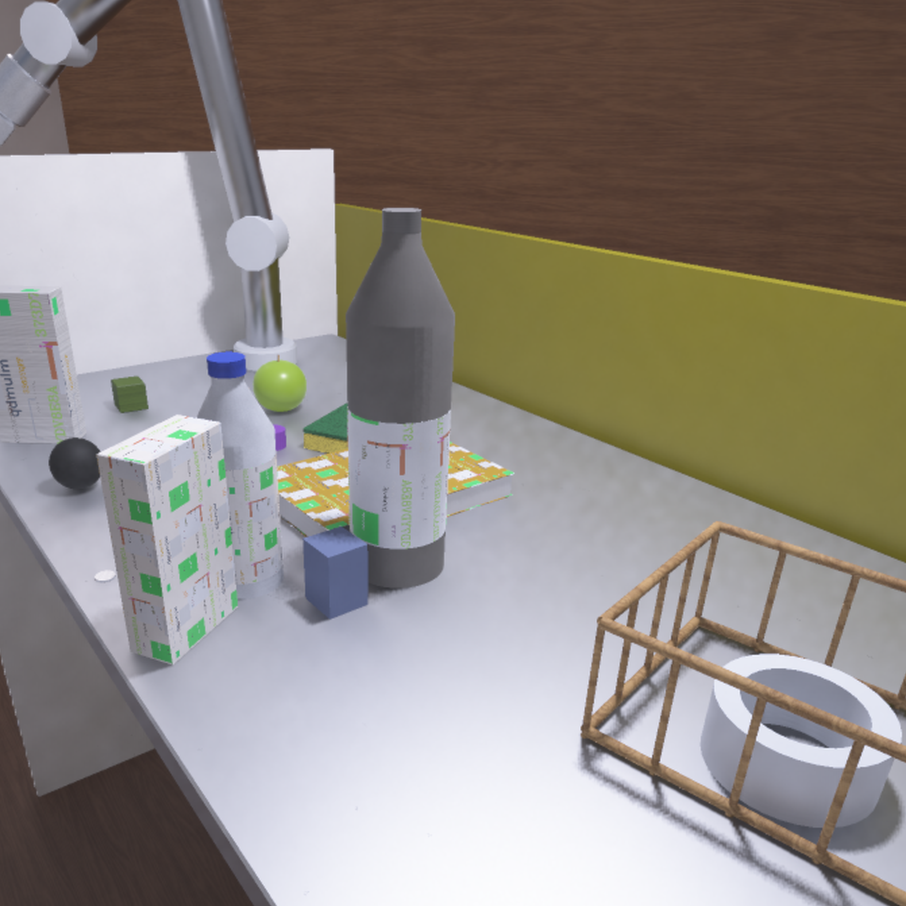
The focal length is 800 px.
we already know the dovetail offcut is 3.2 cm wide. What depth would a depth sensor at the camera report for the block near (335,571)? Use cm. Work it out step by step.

True size ≈ 5.3 cm
Opposite edges: (304, 574), (366, 571)
Size in pixels = √((366 − 304)² + (574 − 571)²) = 62 px
Depth = focal length × true size ÷ size in pixels = 800 × 5.3 ÷ 62 = 68.4 cm
